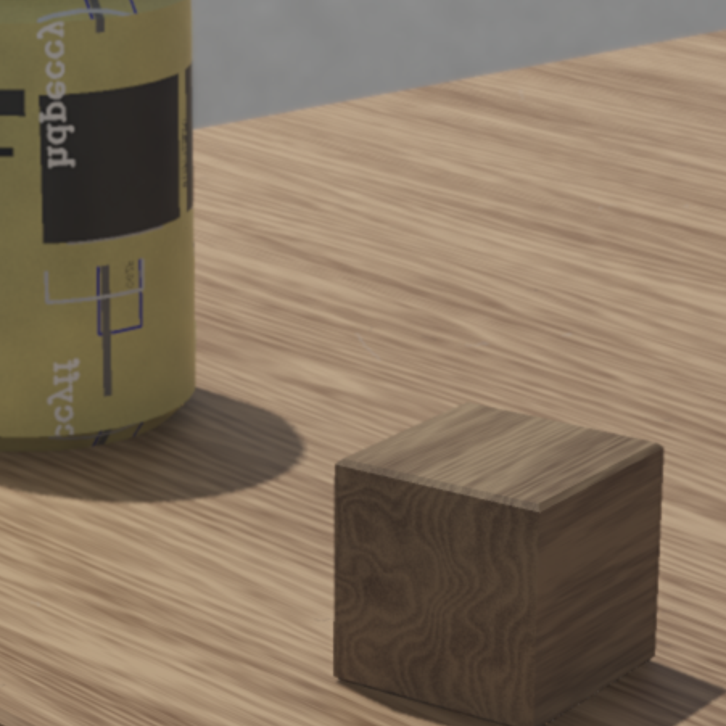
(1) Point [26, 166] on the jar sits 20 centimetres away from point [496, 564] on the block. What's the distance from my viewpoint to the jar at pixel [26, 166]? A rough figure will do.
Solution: That's 76 centimetres.
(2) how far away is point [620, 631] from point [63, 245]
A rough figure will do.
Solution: 20 centimetres
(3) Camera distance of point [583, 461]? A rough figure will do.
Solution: Depth: 64 centimetres.
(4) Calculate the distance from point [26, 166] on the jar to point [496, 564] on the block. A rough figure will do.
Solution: Straight line: 20 centimetres.
